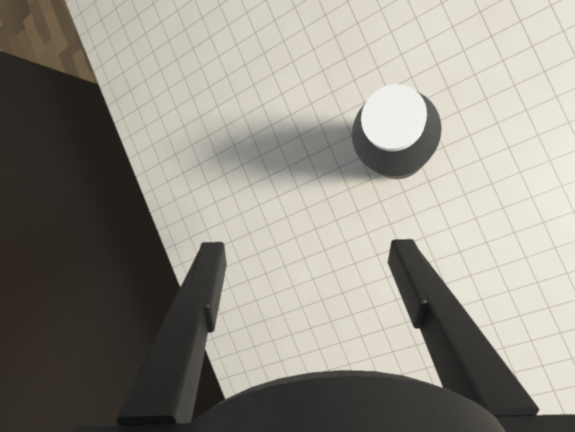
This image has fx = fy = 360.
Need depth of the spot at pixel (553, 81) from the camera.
29 cm.

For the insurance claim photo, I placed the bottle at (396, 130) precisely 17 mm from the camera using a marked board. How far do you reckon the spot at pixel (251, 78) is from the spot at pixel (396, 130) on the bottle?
23.5 cm.

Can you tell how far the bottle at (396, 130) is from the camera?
I think there's been a mix-up: it looks like 17.3 cm, not 17 mm.

